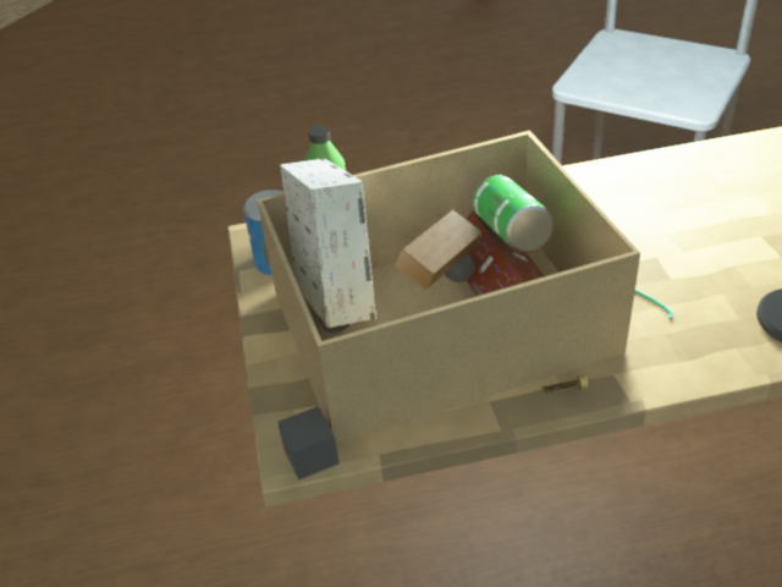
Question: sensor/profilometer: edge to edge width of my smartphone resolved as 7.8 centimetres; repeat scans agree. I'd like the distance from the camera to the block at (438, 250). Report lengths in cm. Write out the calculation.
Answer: Actual size: about 5.7 cm
Opposite edges: (424, 232), (452, 265)
Apparent size = sqrt((452 - 424)^2 + (265 - 232)^2) = 43 px
Focal length: about 900 px
Depth = focal length * actual size / apparent size = 900 * 5.7 / 43 = 119.3 cm
